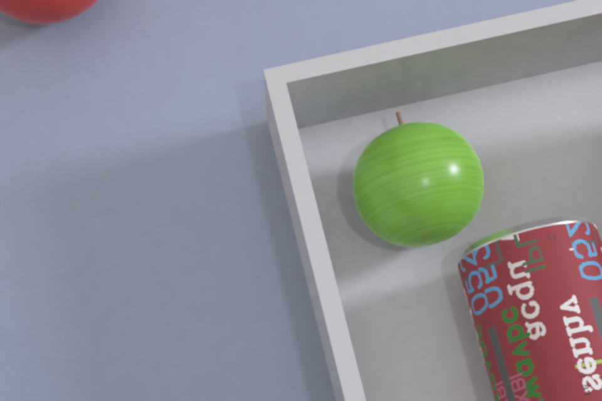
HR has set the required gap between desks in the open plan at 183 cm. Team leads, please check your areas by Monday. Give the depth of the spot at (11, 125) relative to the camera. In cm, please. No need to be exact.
79 cm
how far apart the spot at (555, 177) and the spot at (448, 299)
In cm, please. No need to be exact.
9 cm
